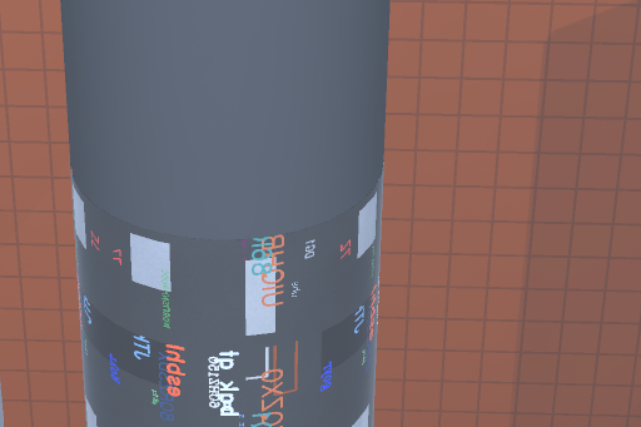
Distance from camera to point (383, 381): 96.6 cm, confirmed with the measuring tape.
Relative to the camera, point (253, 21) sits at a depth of 60.2 cm.
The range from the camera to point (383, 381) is 96.6 cm.
